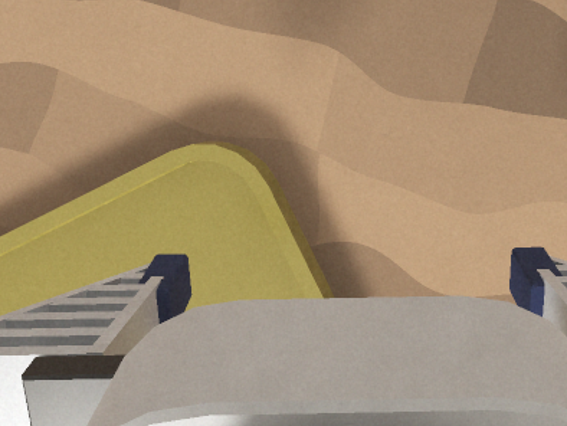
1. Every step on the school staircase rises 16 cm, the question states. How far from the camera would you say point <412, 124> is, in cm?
19.2 centimeters
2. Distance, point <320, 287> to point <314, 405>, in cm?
12 centimeters
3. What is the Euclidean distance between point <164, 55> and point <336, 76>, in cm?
5 centimeters
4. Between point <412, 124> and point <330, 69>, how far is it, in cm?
2.8 centimeters
